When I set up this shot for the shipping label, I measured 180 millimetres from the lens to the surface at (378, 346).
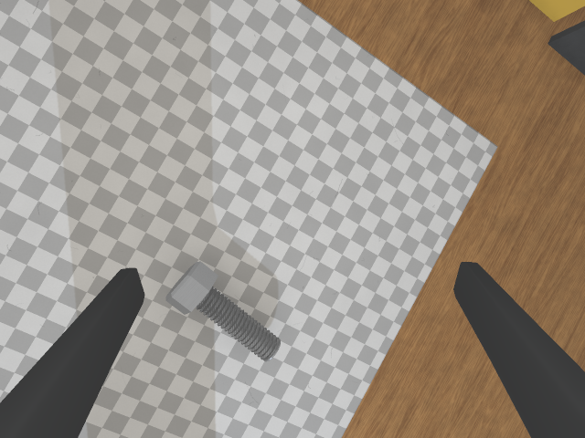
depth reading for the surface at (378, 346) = 180 millimetres
